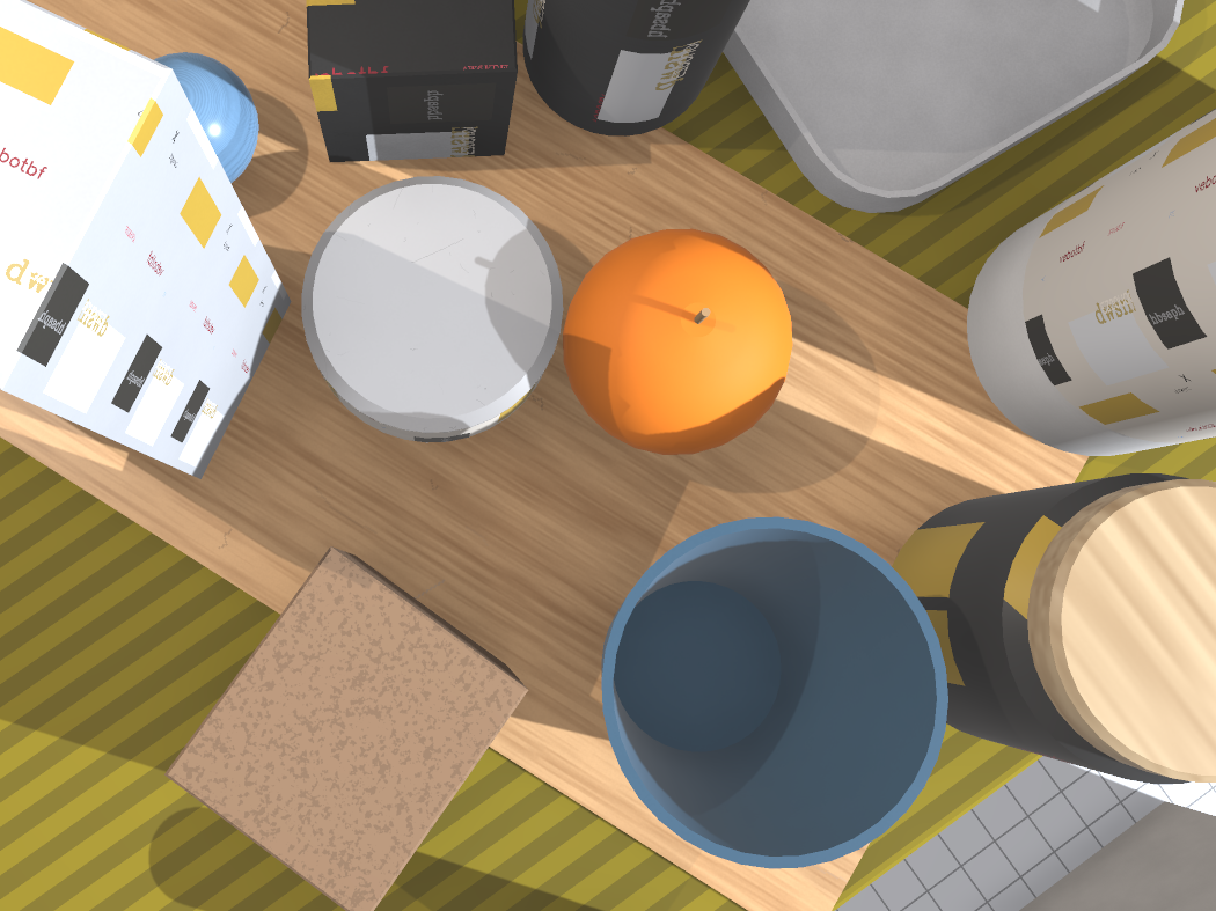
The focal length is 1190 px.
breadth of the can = 8.4 centimeters.
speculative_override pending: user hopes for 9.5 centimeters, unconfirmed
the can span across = 8.4 centimeters.
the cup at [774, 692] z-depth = 39.9 centimeters.
